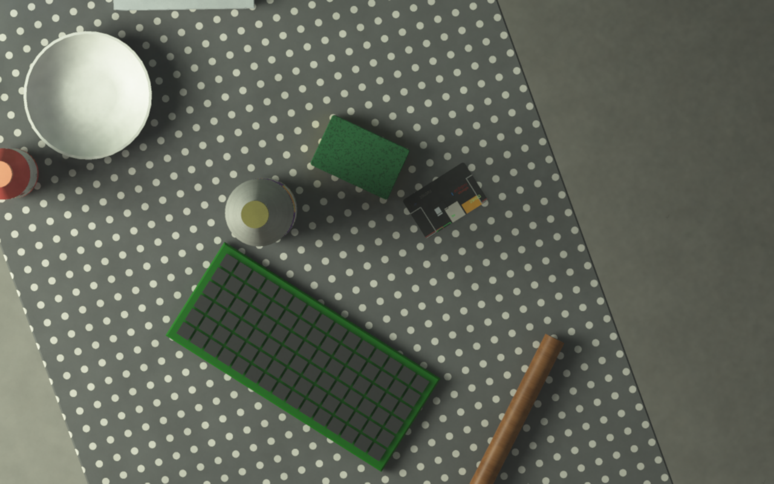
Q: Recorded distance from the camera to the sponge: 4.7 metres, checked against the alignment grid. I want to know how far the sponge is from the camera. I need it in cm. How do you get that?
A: Depth ≈ 470.0 cm (as stated)
So the depth is 470.0 cm.
